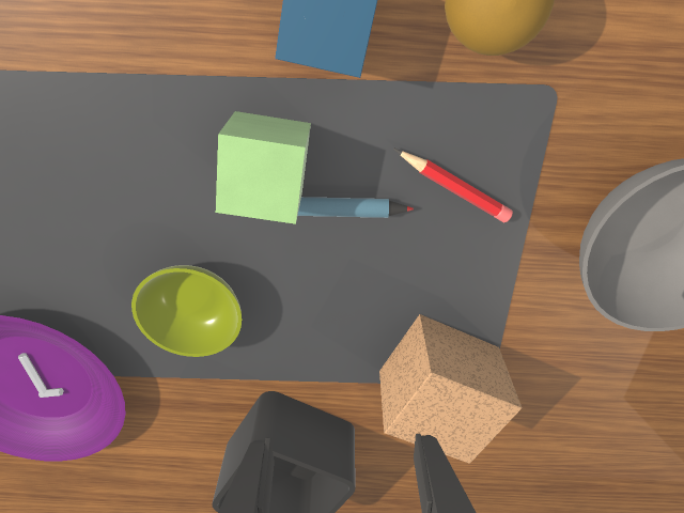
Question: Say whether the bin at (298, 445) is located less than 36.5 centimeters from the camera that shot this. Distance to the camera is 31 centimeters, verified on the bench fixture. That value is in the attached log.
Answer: yes

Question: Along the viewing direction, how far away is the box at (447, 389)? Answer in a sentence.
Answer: Along the camera's viewing axis, the box at (447, 389) is 26.4 centimeters out.

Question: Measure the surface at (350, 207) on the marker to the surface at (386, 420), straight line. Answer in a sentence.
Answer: From the surface at (350, 207) on the marker to the surface at (386, 420) it is 12 centimeters.

